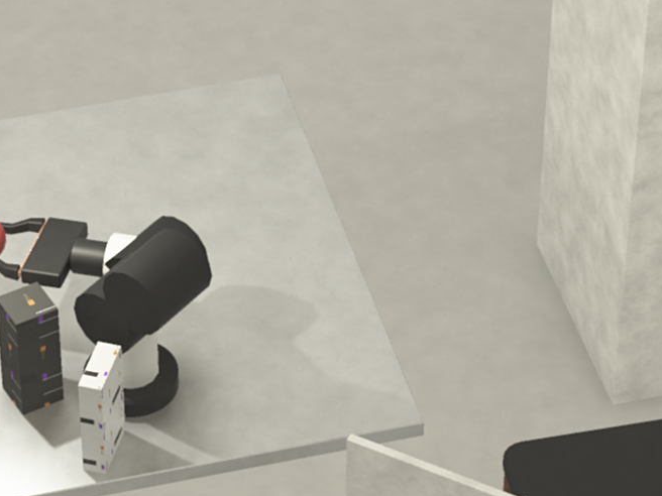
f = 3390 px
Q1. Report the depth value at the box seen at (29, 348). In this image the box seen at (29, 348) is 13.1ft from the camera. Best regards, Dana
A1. 13.1ft

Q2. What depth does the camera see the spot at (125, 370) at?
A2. 13.2ft

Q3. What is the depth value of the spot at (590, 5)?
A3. 16.1ft

